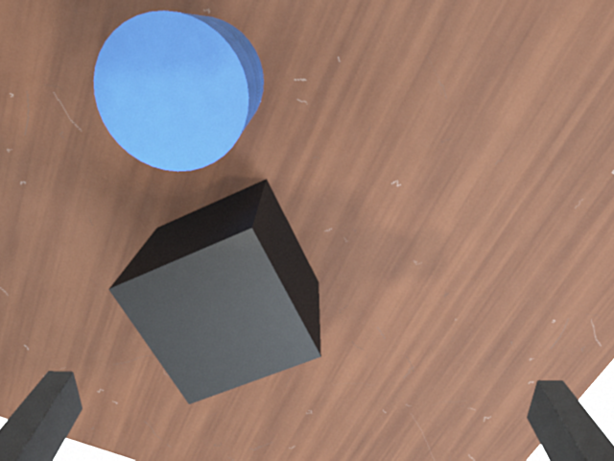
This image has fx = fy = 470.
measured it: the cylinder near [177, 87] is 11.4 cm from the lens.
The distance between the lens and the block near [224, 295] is 13.1 cm.
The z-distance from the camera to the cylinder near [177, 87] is 11.4 cm.
